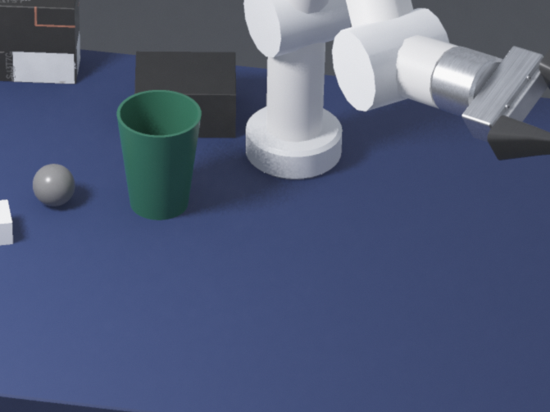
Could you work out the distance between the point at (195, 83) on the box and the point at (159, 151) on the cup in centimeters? About 18 centimetres apart.
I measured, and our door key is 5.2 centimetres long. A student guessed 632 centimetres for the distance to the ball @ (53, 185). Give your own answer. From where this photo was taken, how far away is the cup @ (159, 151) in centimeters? Around 292 centimetres.
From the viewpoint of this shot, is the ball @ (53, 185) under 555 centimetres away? Yes
